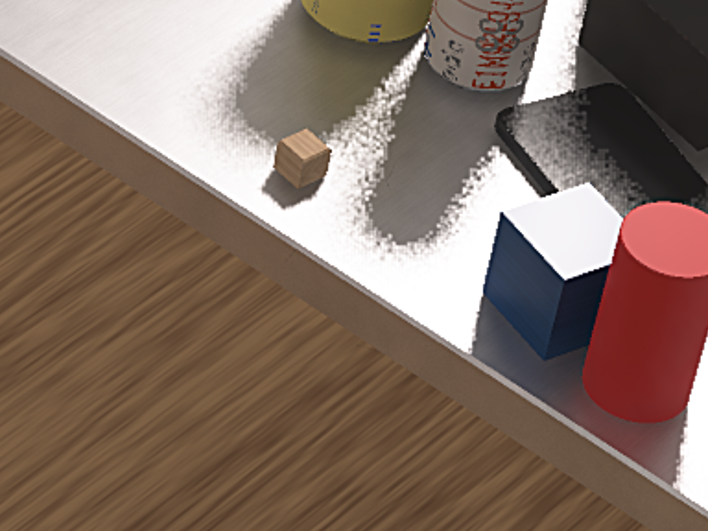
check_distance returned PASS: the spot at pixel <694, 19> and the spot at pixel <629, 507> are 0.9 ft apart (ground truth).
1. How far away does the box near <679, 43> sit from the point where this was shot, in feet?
The depth of the box near <679, 43> is 6.7 ft.
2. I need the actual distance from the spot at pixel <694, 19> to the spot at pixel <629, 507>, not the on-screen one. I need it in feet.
The 3D distance between the spot at pixel <694, 19> and the spot at pixel <629, 507> comes to 0.9 ft.
